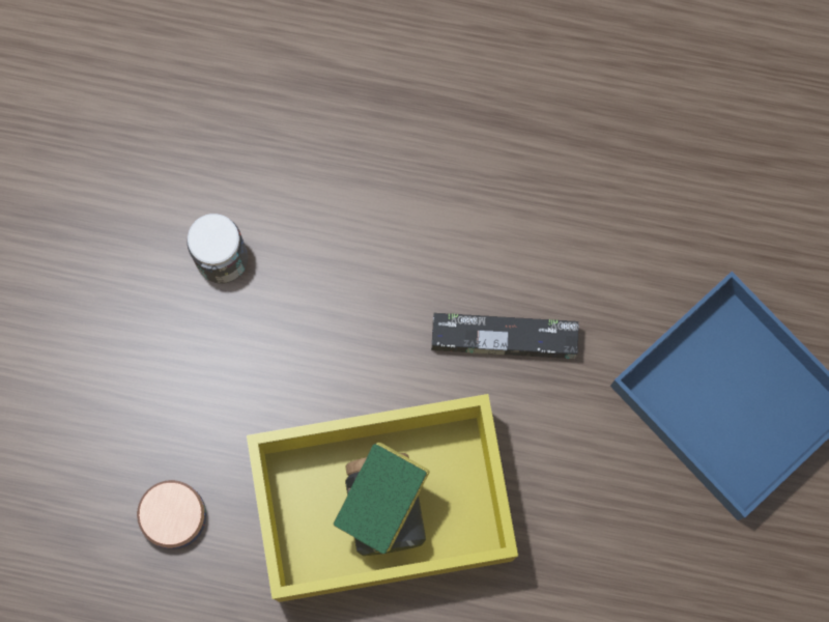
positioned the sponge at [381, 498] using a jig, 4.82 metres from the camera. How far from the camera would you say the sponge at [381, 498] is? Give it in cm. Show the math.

Depth ~ 482.0 cm (given)
So the depth is 482.0 cm.
